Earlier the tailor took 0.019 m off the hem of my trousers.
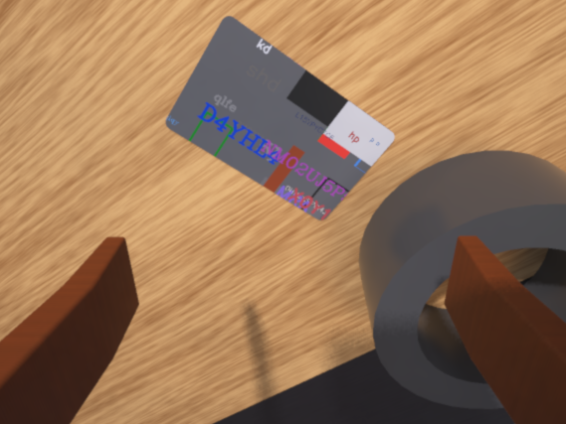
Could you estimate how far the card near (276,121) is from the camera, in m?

0.184 m

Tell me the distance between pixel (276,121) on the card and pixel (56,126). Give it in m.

0.096 m

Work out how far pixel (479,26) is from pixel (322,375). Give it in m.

0.208 m

